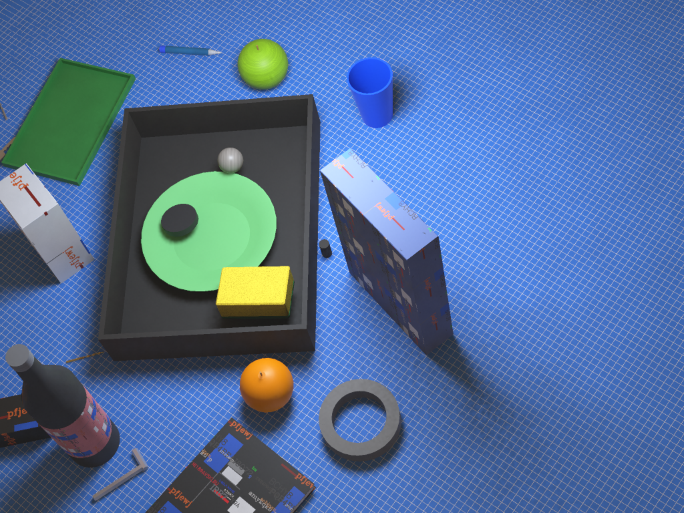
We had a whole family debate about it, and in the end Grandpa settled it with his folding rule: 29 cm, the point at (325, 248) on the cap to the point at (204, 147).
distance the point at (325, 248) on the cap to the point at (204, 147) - 29 cm
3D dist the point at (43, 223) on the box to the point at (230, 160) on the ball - 30 cm
